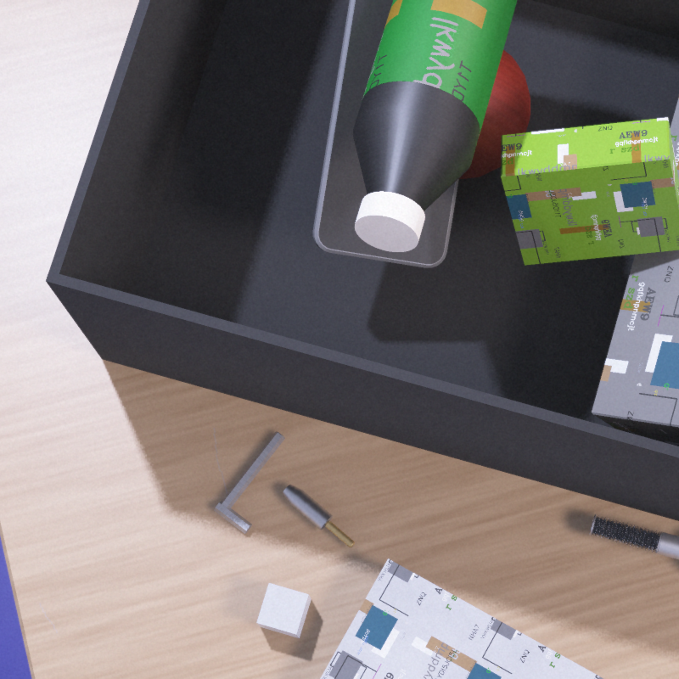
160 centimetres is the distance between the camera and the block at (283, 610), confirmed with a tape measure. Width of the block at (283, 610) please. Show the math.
Distance = 160.0 cm (as stated)
Endpoints: (262, 604), (305, 616)
Size in pixels = √((305 - 262)² + (616 - 604)²) = 45 px
Focal length ≈ 2330 px
Physical size = distance · size in pixels / focal length = 160.0 · 45 / 2330 = 3.1 cm
